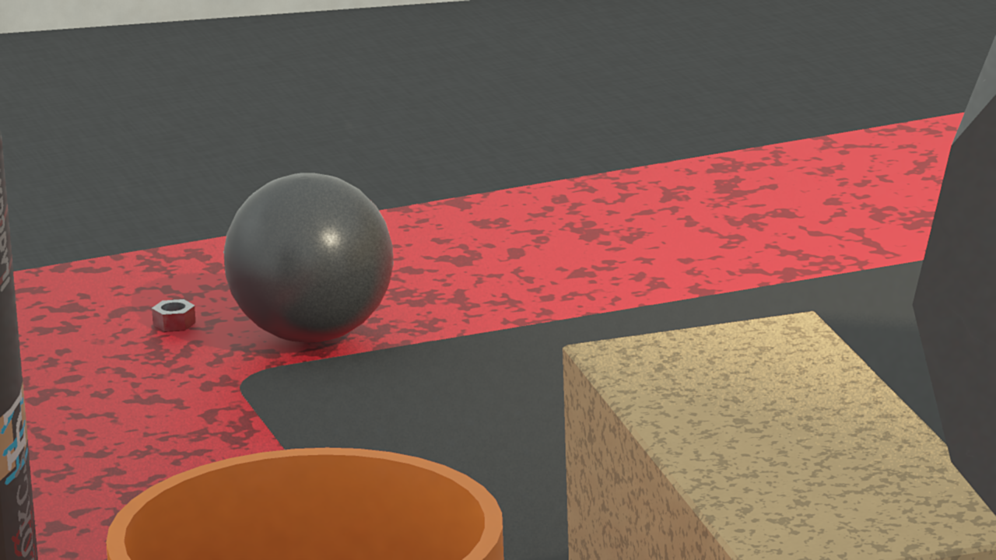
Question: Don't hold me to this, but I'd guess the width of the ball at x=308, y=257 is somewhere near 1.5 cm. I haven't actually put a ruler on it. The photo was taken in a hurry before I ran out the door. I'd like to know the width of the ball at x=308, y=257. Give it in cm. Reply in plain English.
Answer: The true width of the ball at x=308, y=257 is 4.2 cm.

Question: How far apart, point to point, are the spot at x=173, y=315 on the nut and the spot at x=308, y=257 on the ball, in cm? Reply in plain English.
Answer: The distance from the spot at x=173, y=315 on the nut to the spot at x=308, y=257 on the ball is 5.2 cm.

